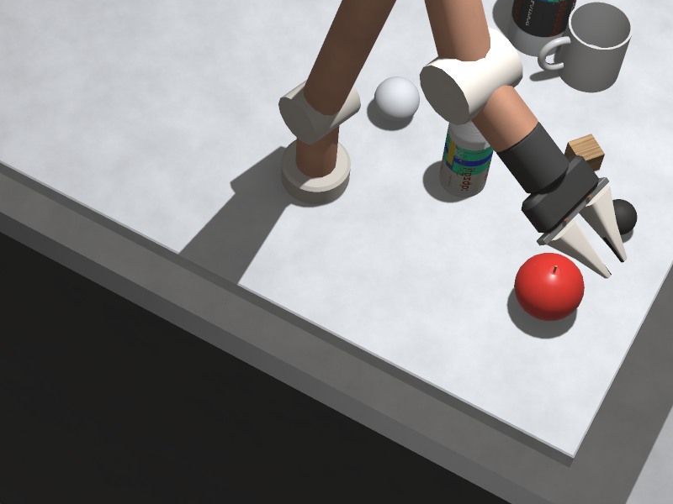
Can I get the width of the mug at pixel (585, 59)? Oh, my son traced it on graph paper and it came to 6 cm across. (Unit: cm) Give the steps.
True size = 6.0 cm (from the question)
Answer: 6.0 cm
